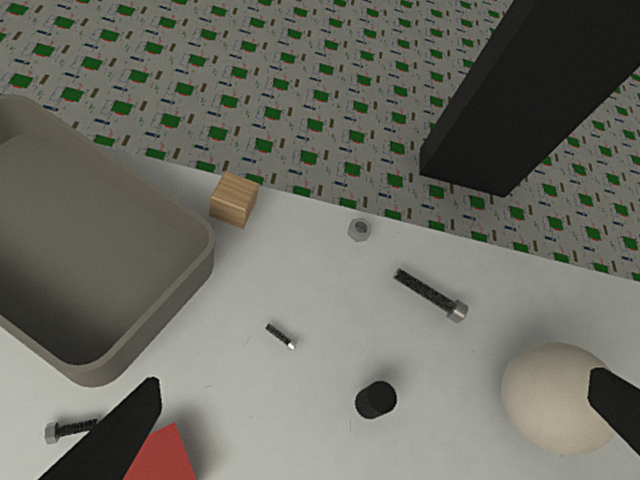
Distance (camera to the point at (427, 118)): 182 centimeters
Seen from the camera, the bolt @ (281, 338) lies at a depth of 28 centimeters.
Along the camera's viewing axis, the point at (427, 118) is 182 centimeters out.
